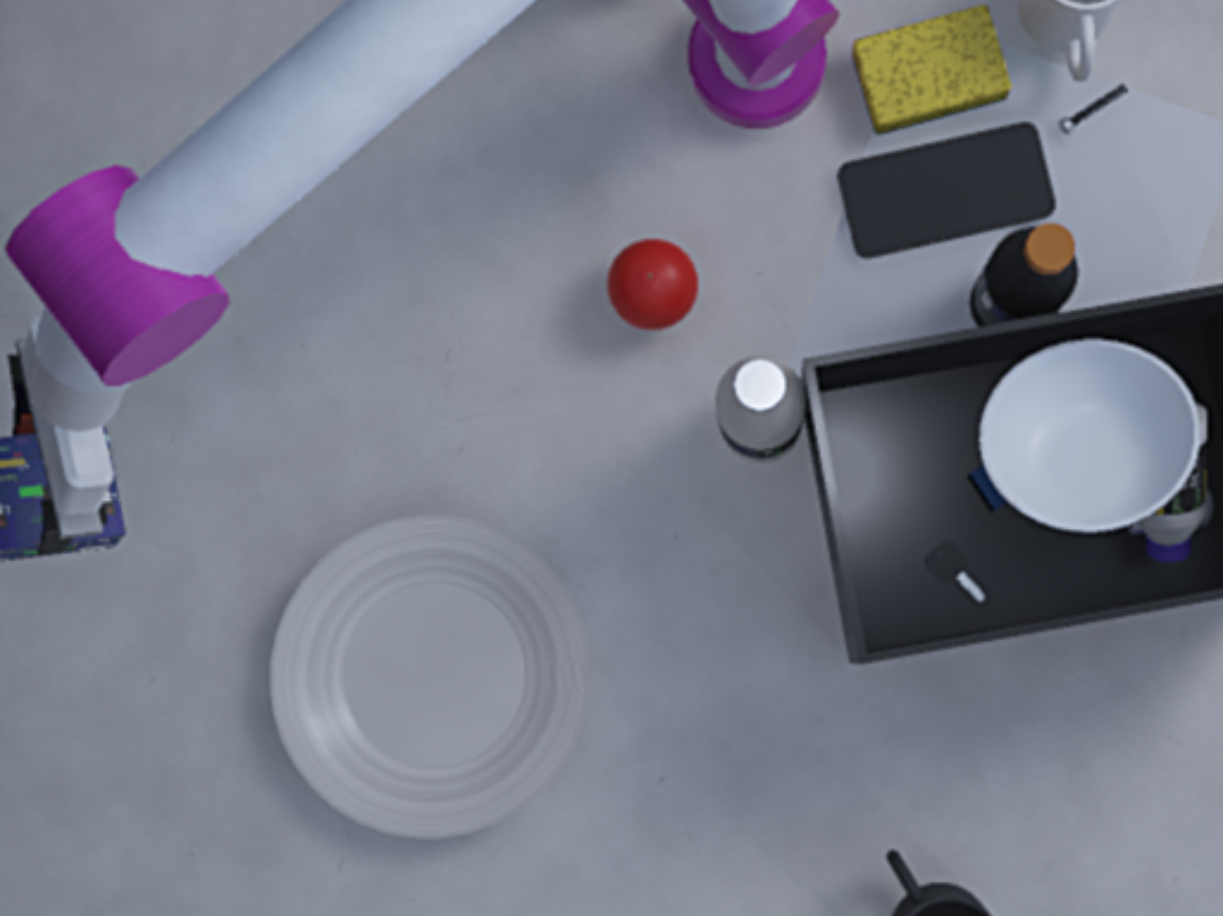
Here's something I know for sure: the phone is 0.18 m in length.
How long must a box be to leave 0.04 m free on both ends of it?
0.26 m
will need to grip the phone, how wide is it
0.09 m
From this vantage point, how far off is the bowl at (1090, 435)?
1.77 m
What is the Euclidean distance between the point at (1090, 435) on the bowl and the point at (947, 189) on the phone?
0.29 m
